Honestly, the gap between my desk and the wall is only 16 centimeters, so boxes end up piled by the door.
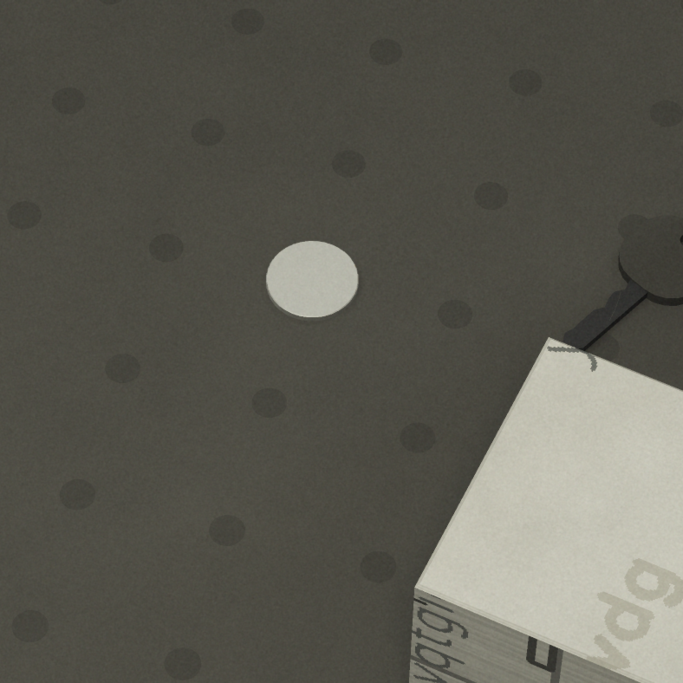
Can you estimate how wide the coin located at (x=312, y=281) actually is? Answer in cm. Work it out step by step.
Distance ≈ 86.3 cm
Endpoints: (266, 281), (358, 281)
Span in pixels = 358 - 266 = 92 px
Focal length ≈ 3670 px
Actual span = distance × span in pixels / focal length = 86.3 × 92 / 3670 = 2.2 cm
